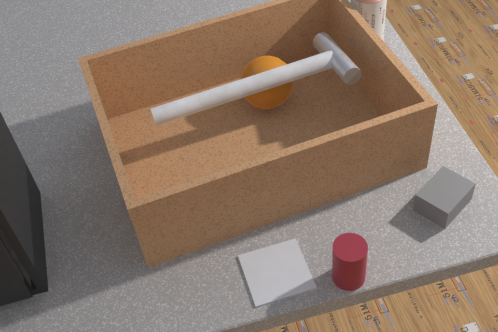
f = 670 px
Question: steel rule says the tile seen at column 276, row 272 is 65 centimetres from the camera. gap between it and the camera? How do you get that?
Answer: Depth = 65.0 cm, as given
No estimate is needed, so the answer is 65.0 cm.
